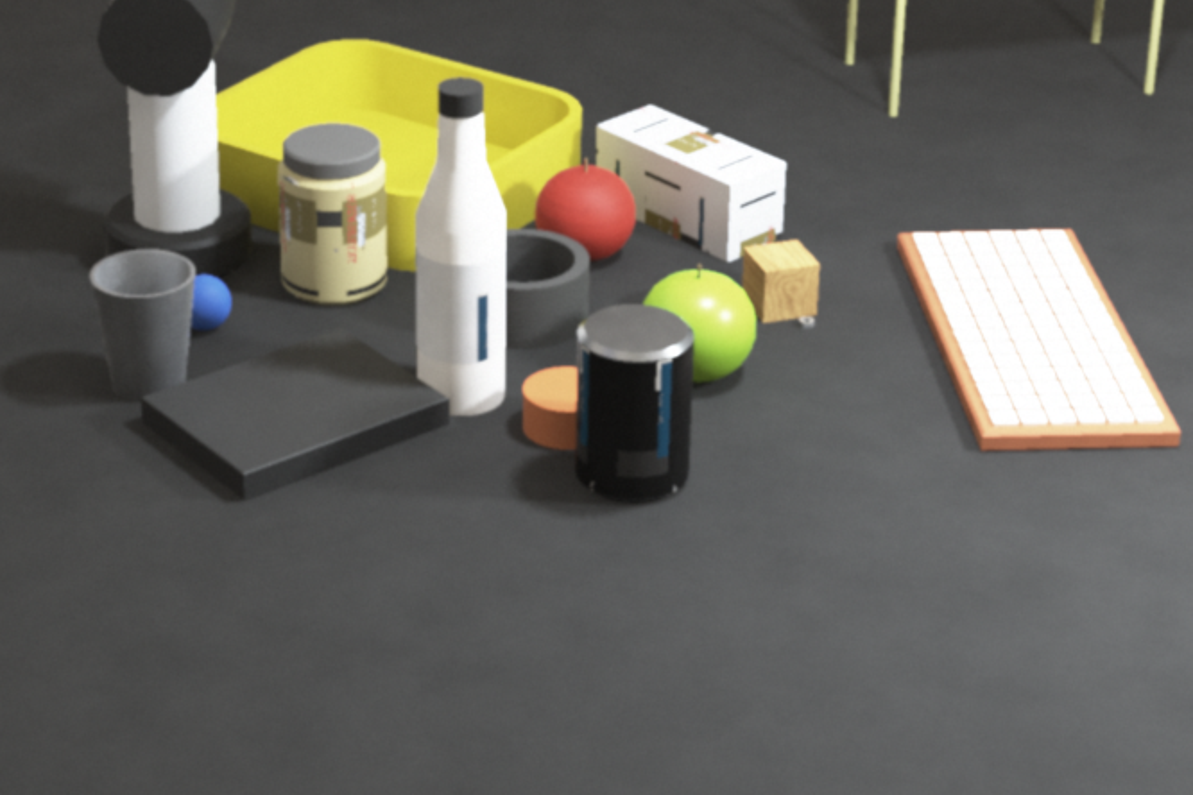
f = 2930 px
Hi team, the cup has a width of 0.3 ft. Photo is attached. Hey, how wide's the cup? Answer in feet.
0.3 ft
